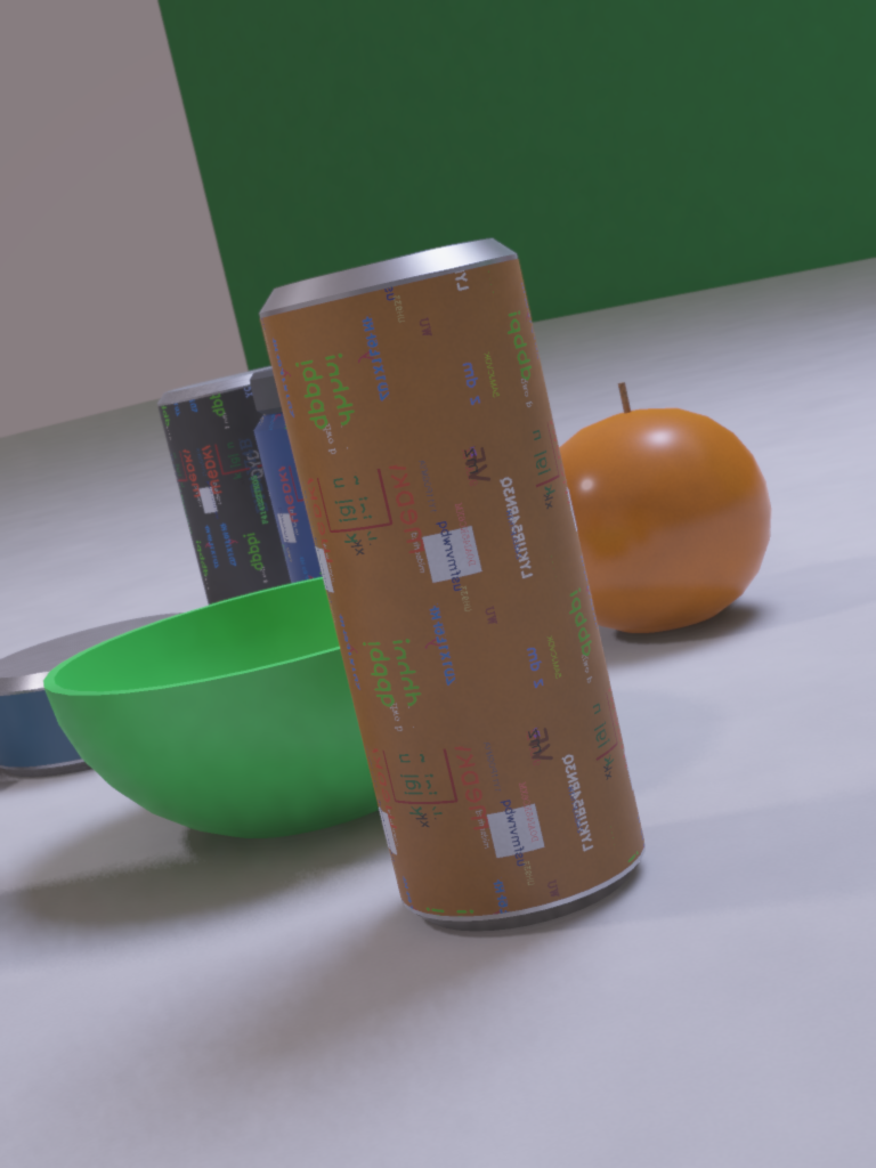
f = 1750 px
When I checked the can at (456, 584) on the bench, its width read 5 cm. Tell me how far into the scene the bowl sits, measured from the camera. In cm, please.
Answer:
40
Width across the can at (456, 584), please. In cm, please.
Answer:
5
